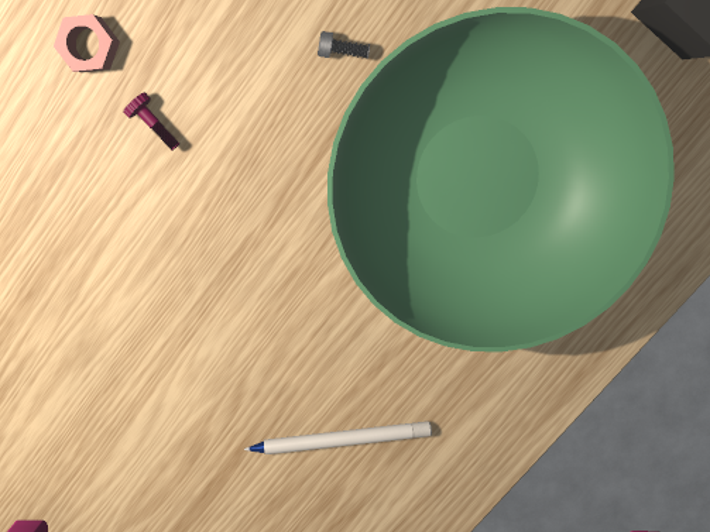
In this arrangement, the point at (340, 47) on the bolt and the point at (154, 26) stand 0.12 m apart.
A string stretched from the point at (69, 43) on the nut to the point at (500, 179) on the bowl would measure 0.29 m.
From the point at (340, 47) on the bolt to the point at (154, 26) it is 0.12 m.
